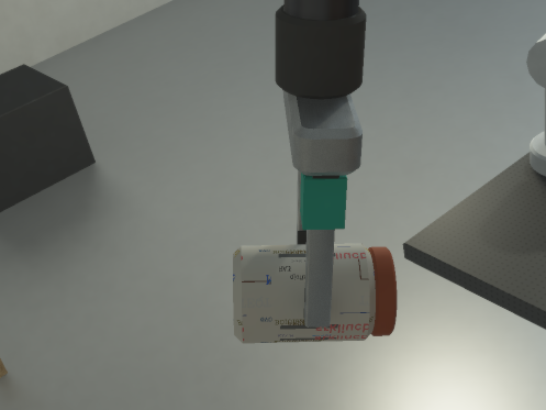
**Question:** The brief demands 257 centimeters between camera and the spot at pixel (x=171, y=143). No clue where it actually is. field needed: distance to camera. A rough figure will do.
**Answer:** Depth: 307 centimeters.

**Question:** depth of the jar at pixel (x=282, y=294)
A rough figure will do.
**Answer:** The camera is 54 centimeters from the jar at pixel (x=282, y=294).

